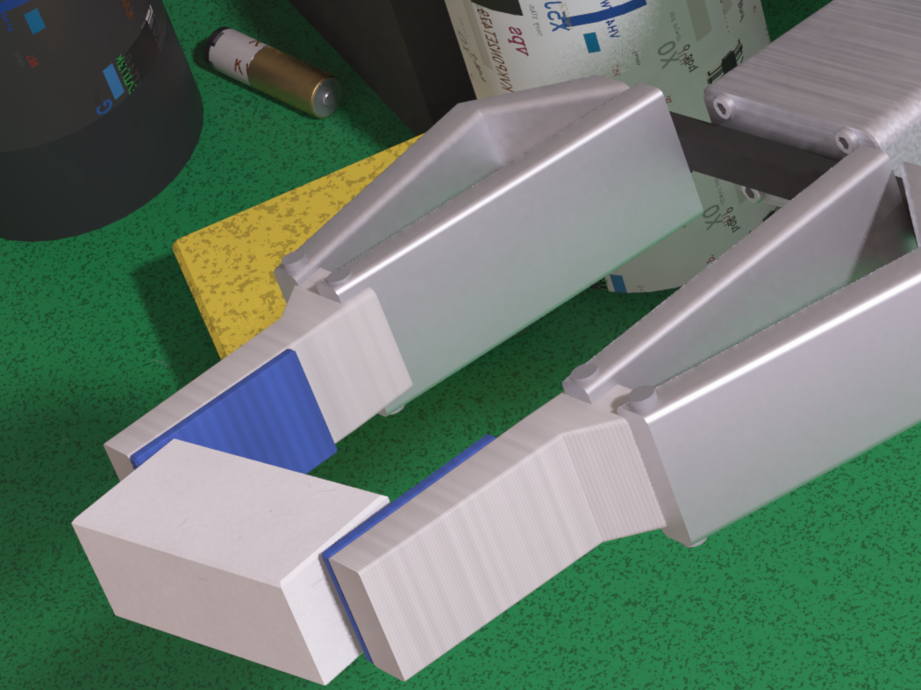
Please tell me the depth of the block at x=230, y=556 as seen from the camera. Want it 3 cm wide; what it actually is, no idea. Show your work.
Actual size ≈ 3.1 cm
Opposite edges: (202, 643), (252, 460)
Size in pixels = √((252 - 202)² + (643 - 460)²) = 190 px
Focal length ≈ 3460 px
Distance from the camera = focal length · actual size / size in pixels = 3460 · 3.1 / 190 = 56.5 cm
